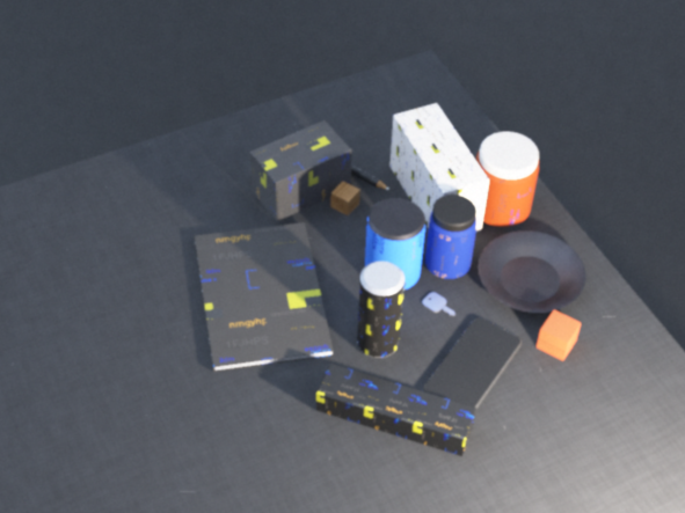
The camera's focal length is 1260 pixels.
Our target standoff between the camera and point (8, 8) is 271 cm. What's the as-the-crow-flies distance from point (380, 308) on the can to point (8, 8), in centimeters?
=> 190 cm
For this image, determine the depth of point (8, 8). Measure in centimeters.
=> 307 cm
